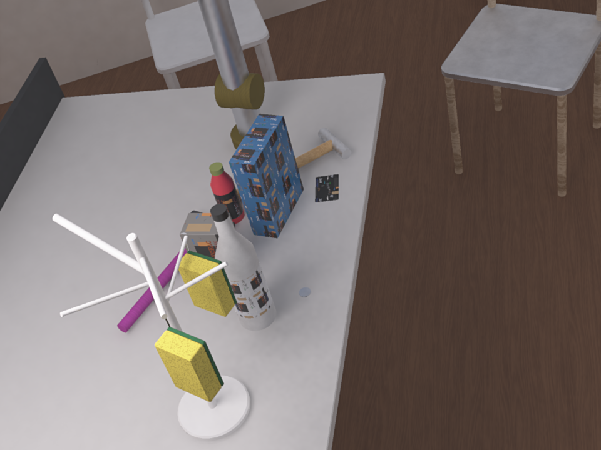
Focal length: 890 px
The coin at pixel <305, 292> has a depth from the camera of 1.8 meters.
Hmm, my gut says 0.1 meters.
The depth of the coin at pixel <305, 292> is 1.8 meters.
